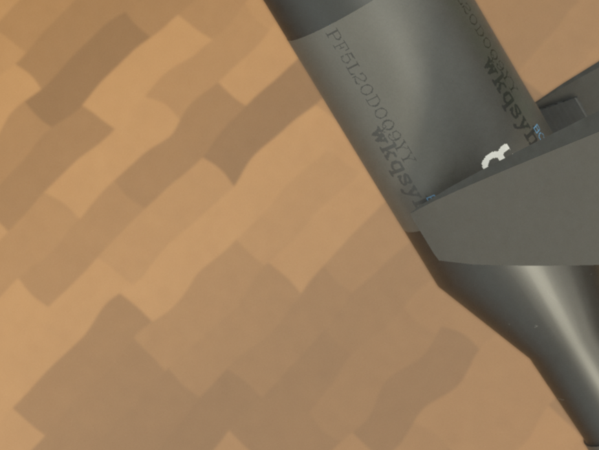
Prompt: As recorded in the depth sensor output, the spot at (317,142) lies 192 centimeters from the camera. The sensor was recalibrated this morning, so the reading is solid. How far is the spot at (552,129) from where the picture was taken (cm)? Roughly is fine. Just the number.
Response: 71

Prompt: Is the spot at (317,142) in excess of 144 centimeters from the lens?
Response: Yep.

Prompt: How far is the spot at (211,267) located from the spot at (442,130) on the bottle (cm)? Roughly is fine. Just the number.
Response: 122

